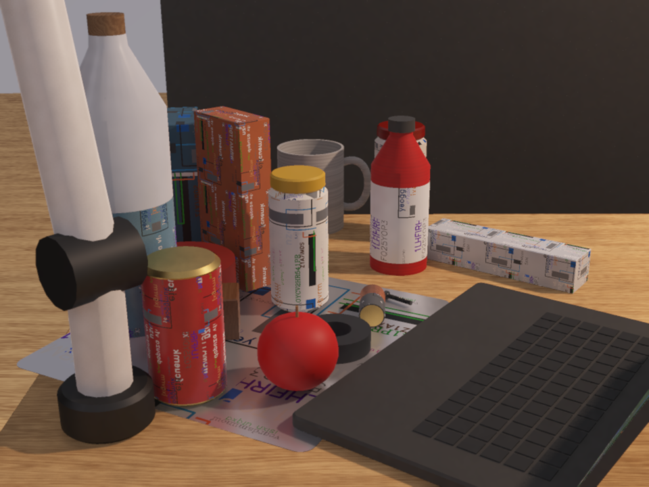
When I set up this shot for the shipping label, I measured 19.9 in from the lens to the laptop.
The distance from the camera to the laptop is 19.9 in.
